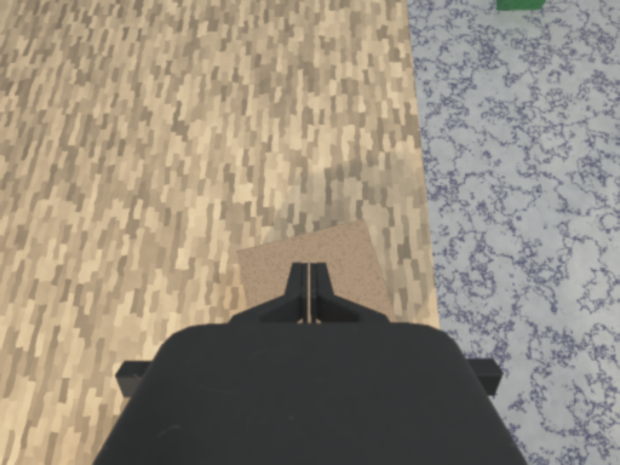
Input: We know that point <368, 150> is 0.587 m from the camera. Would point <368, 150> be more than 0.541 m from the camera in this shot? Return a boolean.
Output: True
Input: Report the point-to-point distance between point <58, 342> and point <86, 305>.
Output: A straight line from point <58, 342> to point <86, 305> would be 0.07 m long.
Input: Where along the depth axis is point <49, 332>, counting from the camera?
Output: Point <49, 332> has a depth from the camera of 0.512 m.
